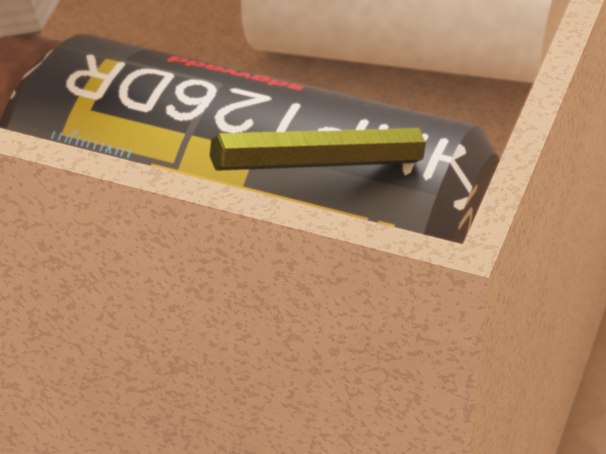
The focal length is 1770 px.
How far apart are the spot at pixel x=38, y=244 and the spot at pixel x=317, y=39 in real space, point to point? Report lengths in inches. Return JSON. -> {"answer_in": 10.3}
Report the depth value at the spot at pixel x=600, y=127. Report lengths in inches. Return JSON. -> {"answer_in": 14.9}
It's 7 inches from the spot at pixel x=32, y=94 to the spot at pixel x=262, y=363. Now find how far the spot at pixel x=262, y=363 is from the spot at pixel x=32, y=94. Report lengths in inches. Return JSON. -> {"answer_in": 7}
